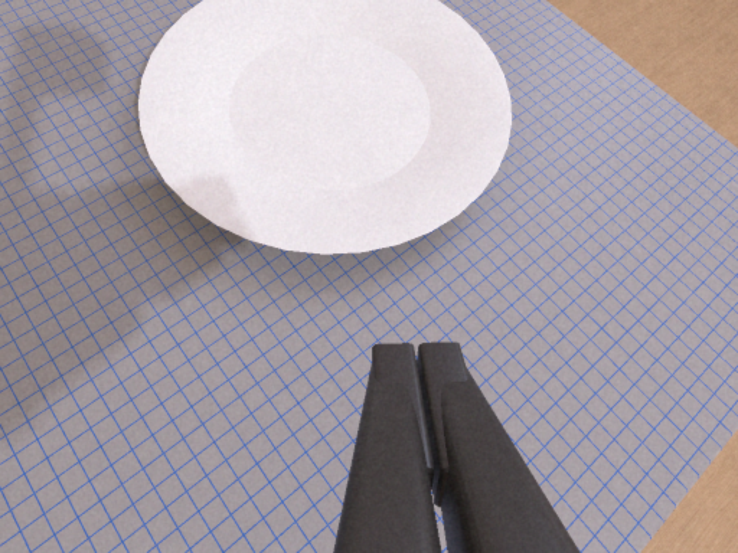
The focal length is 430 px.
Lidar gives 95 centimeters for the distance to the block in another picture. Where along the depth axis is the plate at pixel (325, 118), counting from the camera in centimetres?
Its depth is about 26.5 centimeters.
